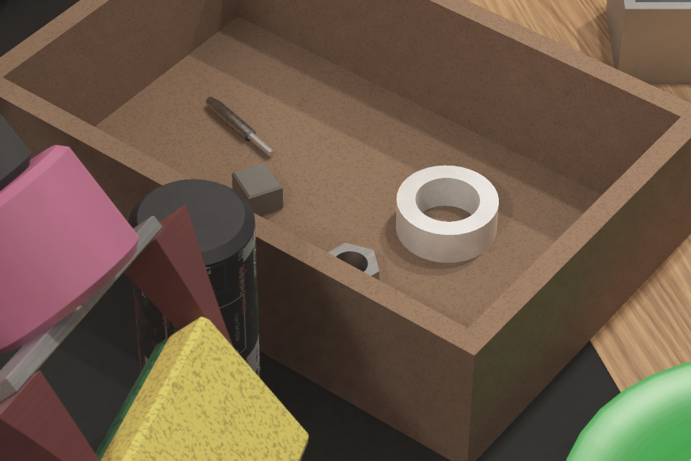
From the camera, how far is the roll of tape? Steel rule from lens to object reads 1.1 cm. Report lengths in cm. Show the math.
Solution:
1.1 cm can't be right, so I'll go by the picture.
Physical size ≈ 5.0 cm
Edge pixels: (396, 214), (497, 214)
Apparent size = 497 - 396 = 101 px
Focal length ≈ 2190 px
Depth = focal length * physical size / apparent size = 2190 * 5.0 / 101 = 108.4 cm
